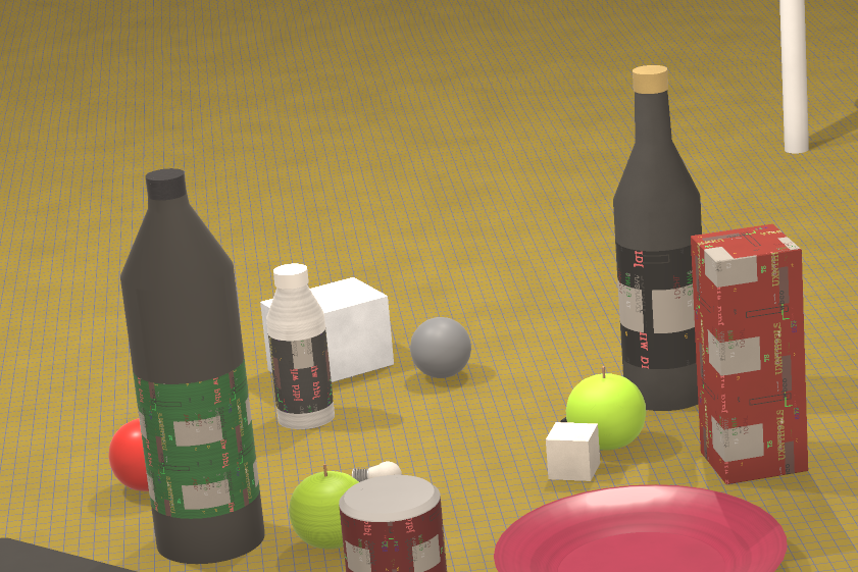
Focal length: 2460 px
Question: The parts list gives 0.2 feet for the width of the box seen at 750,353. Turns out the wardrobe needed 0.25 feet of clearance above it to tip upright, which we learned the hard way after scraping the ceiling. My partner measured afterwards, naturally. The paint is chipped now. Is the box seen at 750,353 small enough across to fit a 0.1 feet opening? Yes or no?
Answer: No

